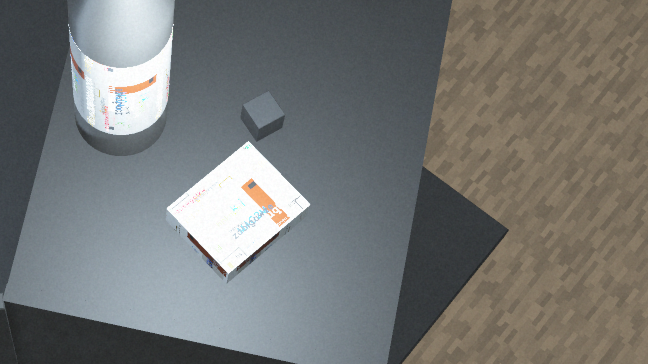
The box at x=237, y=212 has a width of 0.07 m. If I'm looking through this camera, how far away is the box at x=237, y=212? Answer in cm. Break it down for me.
Physical size = 7.0 cm (given)
Endpoints: (194, 248), (280, 175)
Apparent size = √((280 − 194)² + (248 − 175)²) = 113 px
Focal length ≈ 1480 px
Distance = focal length × physical size ÷ apparent size = 1480 × 7.0 ÷ 113 = 91.7 cm
